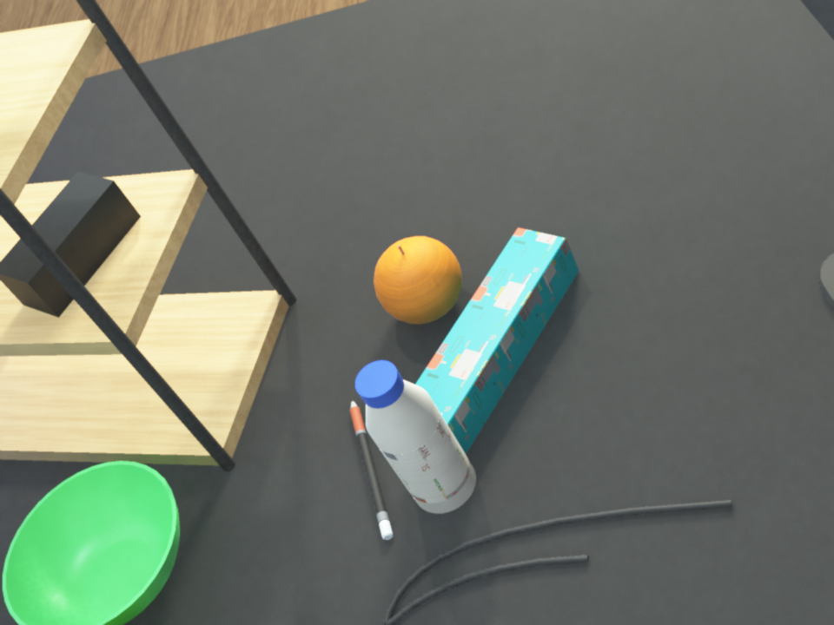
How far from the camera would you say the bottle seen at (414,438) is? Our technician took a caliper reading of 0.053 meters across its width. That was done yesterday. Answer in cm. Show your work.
Physical size ~ 5.3 cm (as stated)
Edge pixels: (384, 455), (441, 417)
Apparent size = sqrt((441 - 384)**2 + (455 - 417)**2) = 69 px
Focal length ~ 1270 px
Depth = focal length * physical size / apparent size = 1270 * 5.3 / 69 = 97.6 cm
